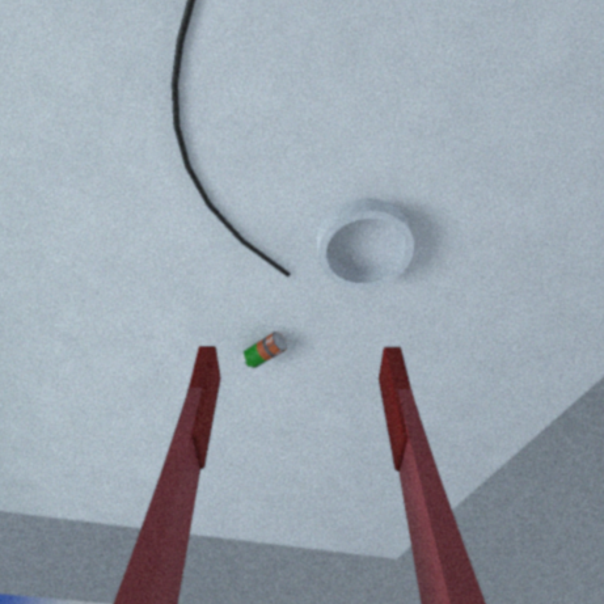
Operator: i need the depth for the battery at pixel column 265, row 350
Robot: around 20.4 inches
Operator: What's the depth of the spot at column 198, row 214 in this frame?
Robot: around 16.6 inches
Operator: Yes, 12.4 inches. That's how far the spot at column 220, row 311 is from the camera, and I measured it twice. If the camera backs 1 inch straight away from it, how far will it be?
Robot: 13.4 inches
